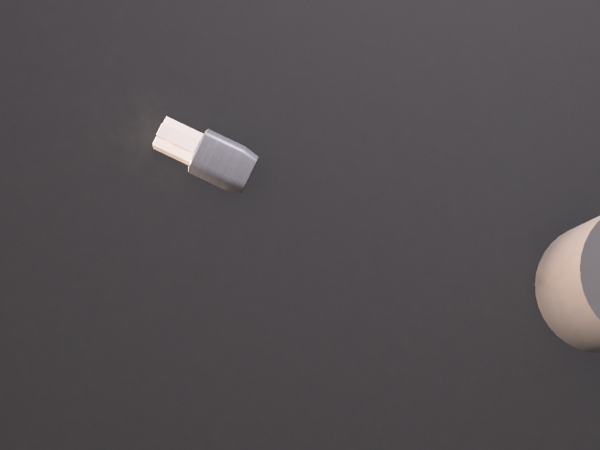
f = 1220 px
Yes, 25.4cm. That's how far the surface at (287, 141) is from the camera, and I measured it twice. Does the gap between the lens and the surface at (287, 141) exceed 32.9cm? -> Nope
